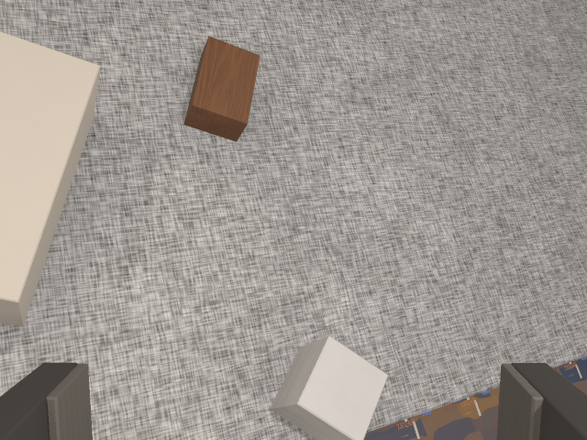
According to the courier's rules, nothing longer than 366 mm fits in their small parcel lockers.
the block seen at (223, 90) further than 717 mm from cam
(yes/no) no
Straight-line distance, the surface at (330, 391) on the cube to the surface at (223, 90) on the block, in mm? 248 mm
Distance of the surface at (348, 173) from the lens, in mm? 493 mm
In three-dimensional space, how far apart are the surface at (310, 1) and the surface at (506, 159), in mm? 272 mm
